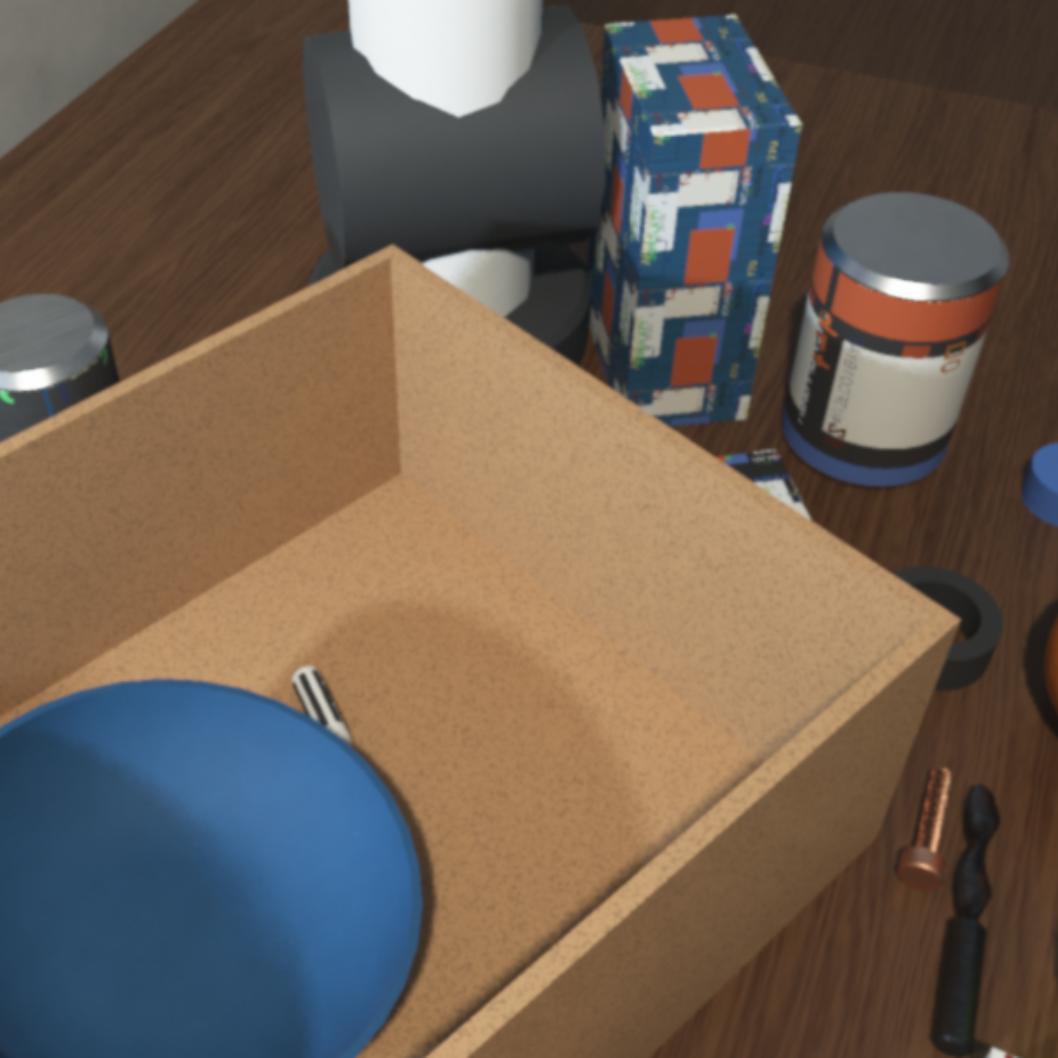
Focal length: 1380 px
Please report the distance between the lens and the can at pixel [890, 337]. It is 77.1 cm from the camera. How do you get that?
Distance from the camera ≈ 77.1 cm (given)
Answer: 77.1 cm
